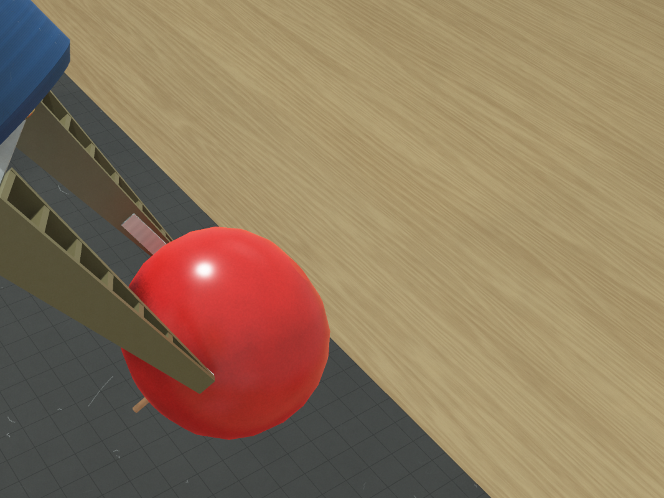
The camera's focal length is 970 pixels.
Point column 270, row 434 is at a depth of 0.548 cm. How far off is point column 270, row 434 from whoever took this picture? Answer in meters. 0.548 cm can't be right. It looks like about 0.548 m.
